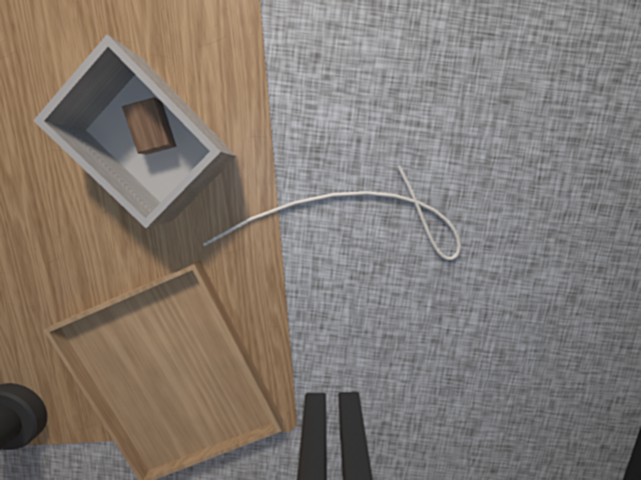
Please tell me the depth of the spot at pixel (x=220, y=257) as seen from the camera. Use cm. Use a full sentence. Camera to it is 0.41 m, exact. The range from the camera to the spot at pixel (x=220, y=257) is 41 cm.
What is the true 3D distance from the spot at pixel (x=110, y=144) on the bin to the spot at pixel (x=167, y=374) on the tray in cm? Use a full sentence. Measured in 3D, the distance from the spot at pixel (x=110, y=144) on the bin to the spot at pixel (x=167, y=374) on the tray is 30.4 cm.
